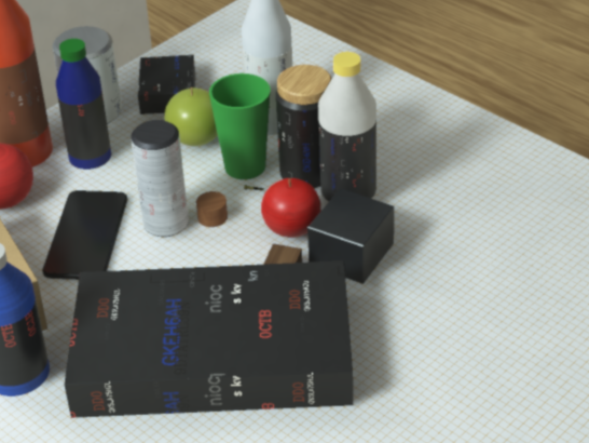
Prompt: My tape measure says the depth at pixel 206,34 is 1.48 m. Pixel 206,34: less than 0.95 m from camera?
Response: No.

